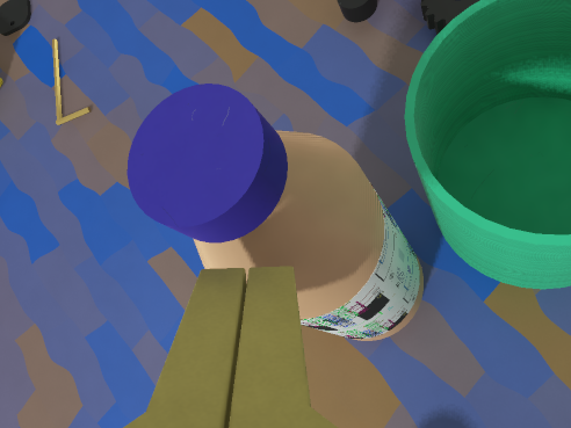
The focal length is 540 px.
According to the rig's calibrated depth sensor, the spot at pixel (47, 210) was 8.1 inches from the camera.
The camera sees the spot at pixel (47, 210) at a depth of 8.1 inches.
